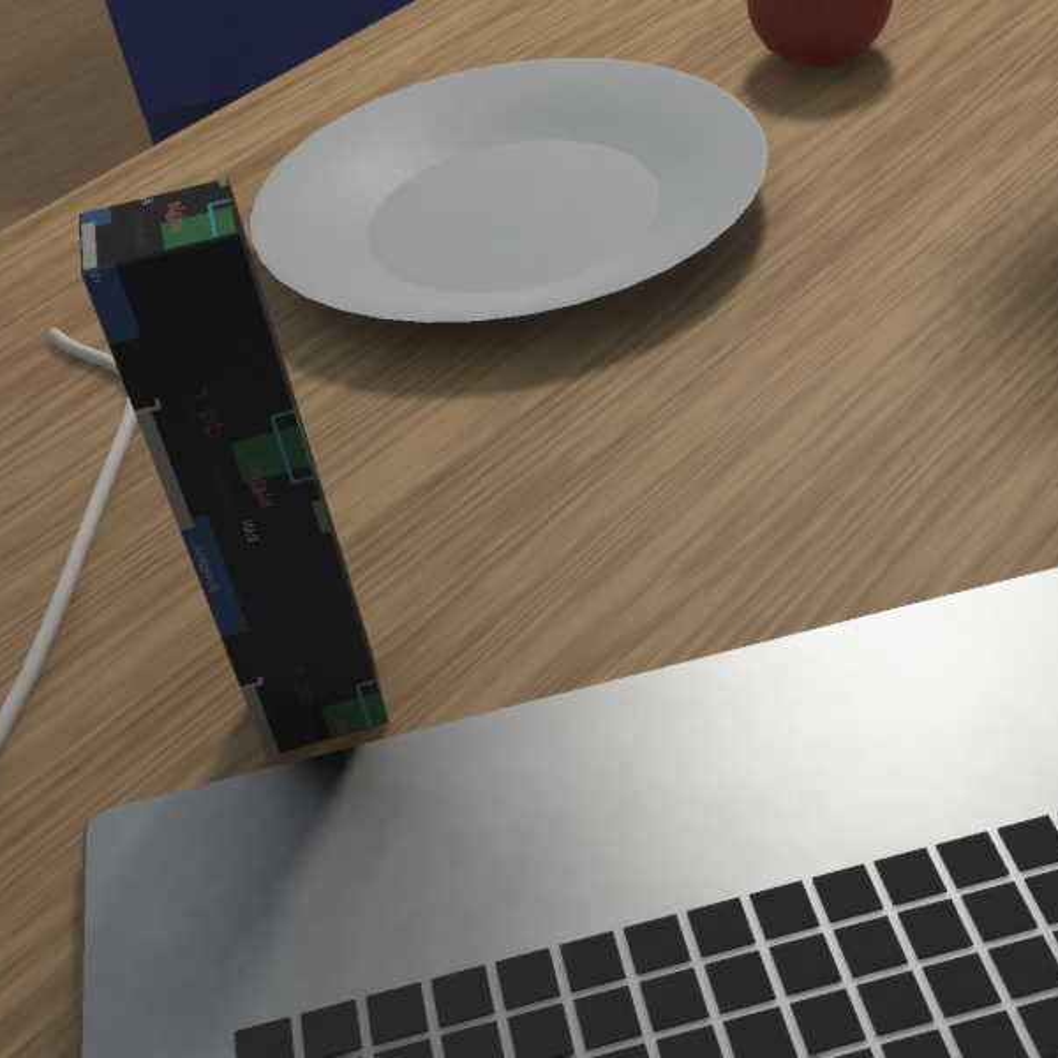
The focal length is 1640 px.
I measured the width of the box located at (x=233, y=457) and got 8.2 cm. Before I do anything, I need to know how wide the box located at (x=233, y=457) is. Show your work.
Actual size ~ 8.2 cm (as stated)
Answer: 8.2 cm
